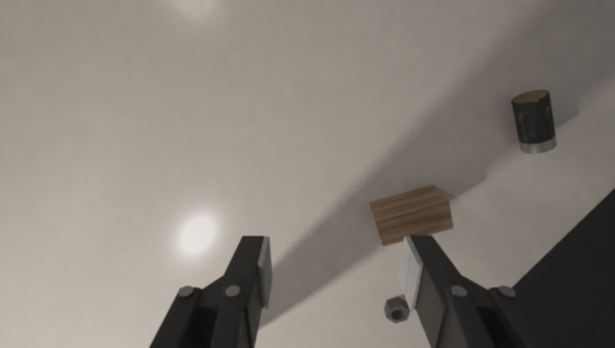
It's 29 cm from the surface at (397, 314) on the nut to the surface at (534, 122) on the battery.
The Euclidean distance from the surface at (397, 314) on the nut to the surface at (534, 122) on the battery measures 29 cm.
